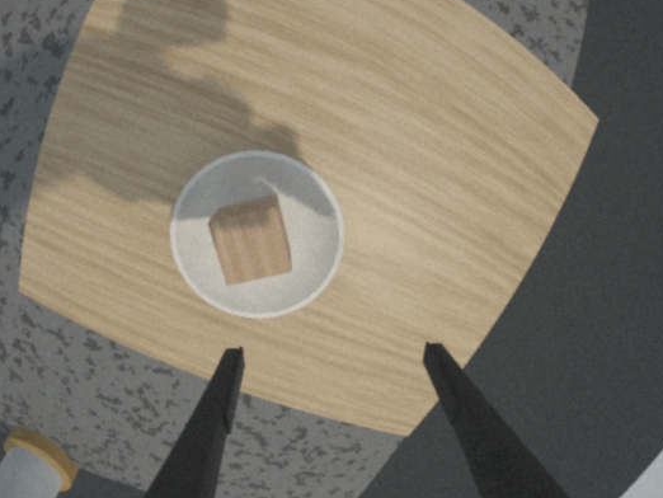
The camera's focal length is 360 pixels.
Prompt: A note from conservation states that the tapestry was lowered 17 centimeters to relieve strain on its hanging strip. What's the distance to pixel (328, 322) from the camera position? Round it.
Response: roughly 24 centimeters

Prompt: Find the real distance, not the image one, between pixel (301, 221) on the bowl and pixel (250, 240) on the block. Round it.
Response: roughly 4 centimeters

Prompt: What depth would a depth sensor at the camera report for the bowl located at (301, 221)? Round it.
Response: roughly 21 centimeters

